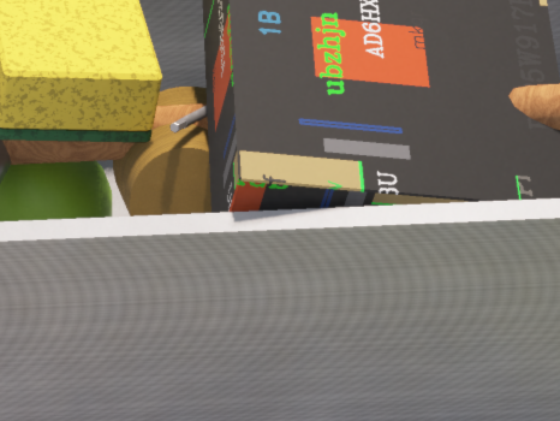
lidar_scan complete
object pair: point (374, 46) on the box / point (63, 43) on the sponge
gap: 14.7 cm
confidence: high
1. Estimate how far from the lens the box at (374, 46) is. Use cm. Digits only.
108.2
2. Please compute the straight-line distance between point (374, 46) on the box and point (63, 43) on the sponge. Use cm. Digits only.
14.7
